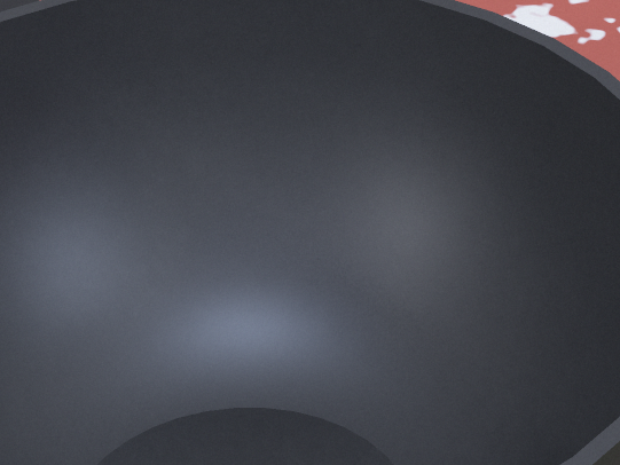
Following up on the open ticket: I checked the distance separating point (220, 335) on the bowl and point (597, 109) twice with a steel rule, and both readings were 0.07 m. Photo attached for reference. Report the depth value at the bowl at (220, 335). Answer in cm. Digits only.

36.7

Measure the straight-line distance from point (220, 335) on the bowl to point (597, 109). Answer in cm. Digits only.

7

